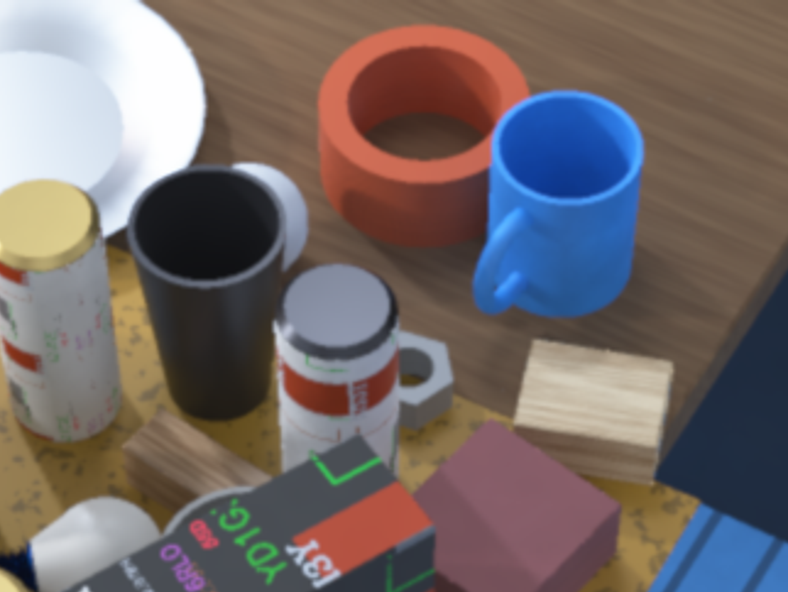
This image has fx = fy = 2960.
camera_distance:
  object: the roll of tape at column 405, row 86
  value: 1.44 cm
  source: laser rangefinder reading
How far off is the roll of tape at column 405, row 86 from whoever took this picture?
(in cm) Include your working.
1.44 cm can't be right, so I'll go by the picture.
True size: about 8.9 cm
Edges: (318, 104), (489, 156)
Apparent size = sqrt((489 - 318)^2 + (156 - 104)^2) = 179 px
Depth = focal length * true size / apparent size = 2960 * 8.9 / 179 = 147.2 cm
